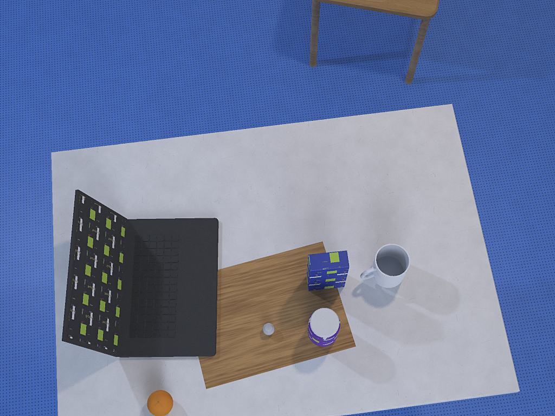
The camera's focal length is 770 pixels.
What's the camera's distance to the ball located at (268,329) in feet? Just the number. 6.1
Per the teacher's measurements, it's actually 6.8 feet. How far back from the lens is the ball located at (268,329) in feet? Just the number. 6.8
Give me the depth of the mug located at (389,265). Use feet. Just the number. 7.1
